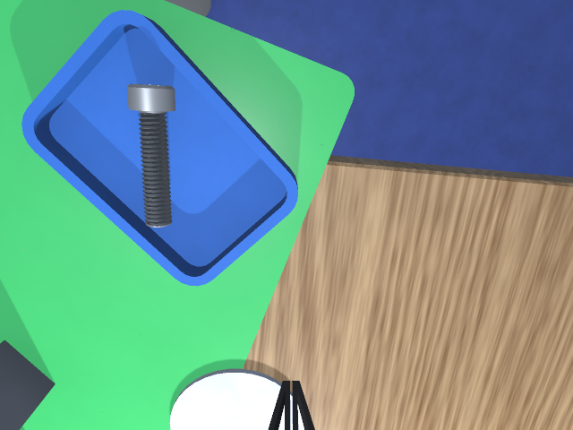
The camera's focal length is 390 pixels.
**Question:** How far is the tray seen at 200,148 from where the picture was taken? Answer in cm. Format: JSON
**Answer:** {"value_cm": 23.3}

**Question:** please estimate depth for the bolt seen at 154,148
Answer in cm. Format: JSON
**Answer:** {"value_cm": 21.6}

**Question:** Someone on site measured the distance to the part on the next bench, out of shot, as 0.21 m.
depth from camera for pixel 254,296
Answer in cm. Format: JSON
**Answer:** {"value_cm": 26.8}

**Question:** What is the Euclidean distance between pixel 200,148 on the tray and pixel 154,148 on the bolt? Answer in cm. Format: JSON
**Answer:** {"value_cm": 2.8}

